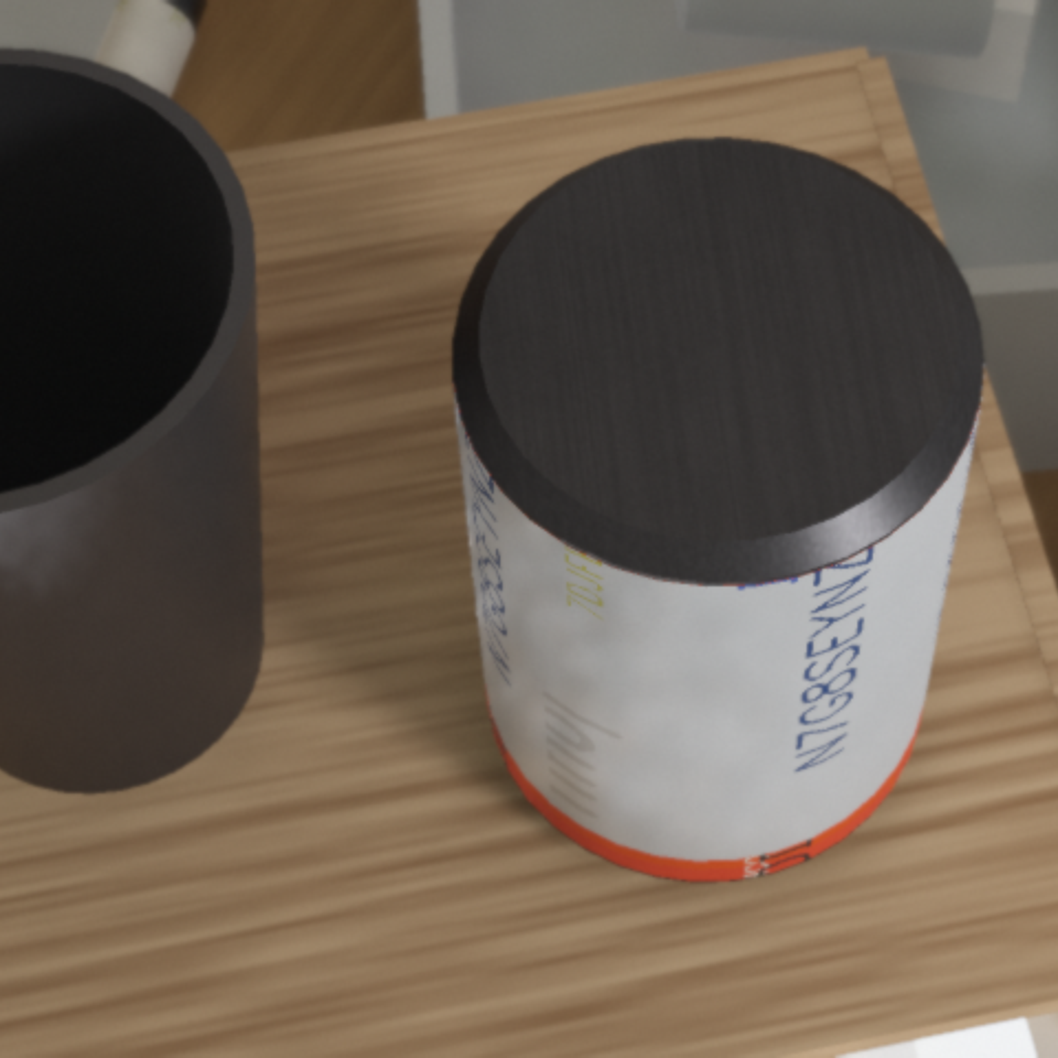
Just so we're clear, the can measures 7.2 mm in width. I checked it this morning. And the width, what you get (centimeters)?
About 7.2 centimetres, going by the photo. Is 7.2 mm a typo?
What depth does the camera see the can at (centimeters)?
~37.7 centimetres
